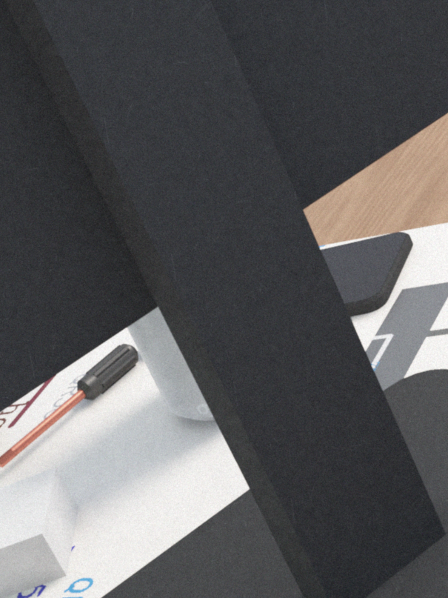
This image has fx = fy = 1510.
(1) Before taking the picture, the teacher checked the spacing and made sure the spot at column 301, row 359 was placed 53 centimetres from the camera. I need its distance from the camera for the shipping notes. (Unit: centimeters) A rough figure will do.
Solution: 53 centimetres
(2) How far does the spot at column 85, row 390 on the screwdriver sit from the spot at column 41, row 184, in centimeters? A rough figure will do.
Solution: 34 centimetres
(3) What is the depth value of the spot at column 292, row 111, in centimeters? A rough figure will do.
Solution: 54 centimetres
